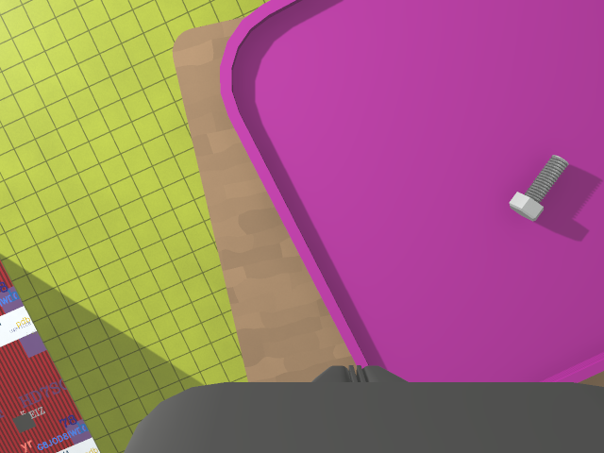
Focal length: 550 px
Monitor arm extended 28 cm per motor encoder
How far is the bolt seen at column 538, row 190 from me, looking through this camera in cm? about 30 cm
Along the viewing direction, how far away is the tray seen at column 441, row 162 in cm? about 31 cm
